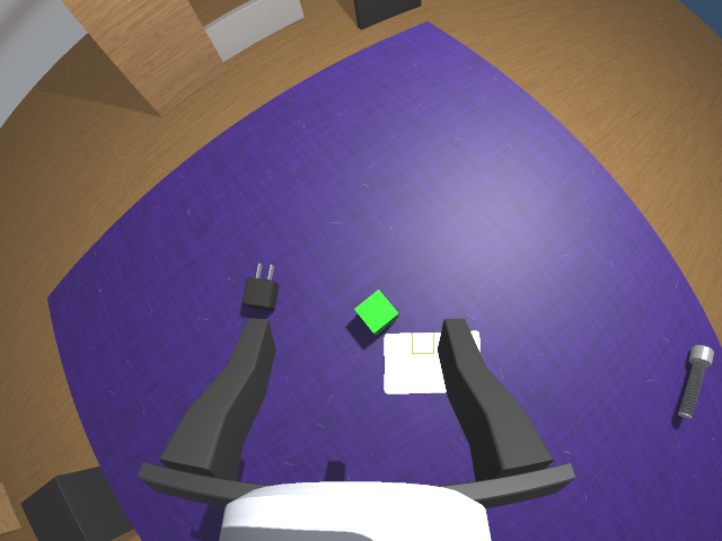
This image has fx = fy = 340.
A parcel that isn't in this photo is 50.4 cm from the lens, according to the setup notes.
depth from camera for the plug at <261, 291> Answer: 29.7 cm
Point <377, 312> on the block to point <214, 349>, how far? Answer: 17 cm
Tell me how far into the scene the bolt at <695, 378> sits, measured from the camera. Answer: 22 cm
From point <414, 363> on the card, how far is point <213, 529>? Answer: 28.1 cm
